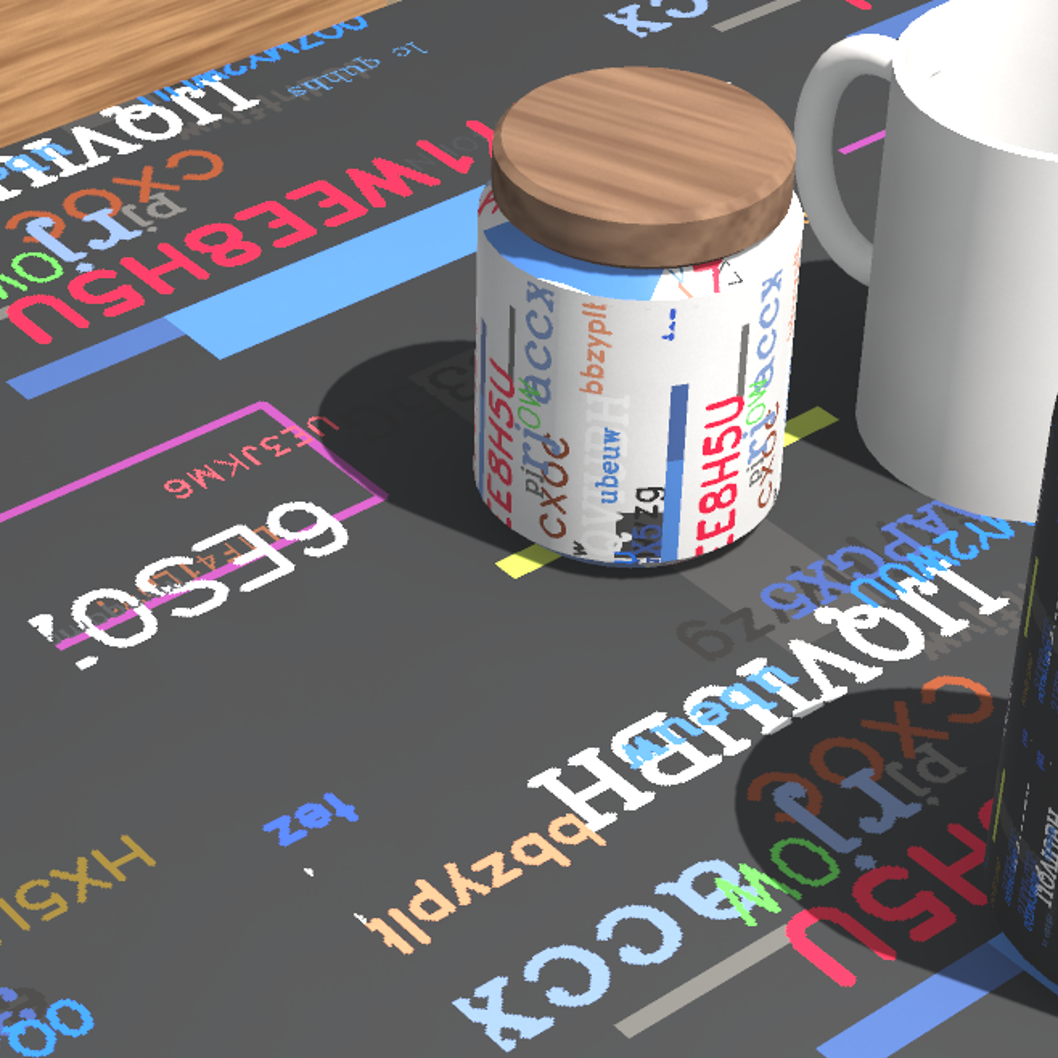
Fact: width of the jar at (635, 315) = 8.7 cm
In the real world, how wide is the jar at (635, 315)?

8.7 cm.

